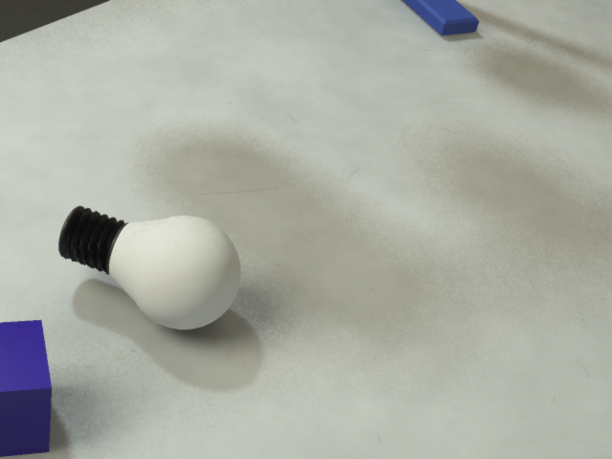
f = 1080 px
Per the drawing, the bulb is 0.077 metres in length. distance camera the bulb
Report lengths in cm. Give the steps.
Physical size = 7.7 cm (your figure)
Edge pixels: (79, 263), (241, 277)
Size in pixels = sqrt((241 - 79)**2 + (277 - 263)**2) = 163 px
Depth = focal length * physical size / size in pixels = 1080 * 7.7 / 163 = 51.0 cm
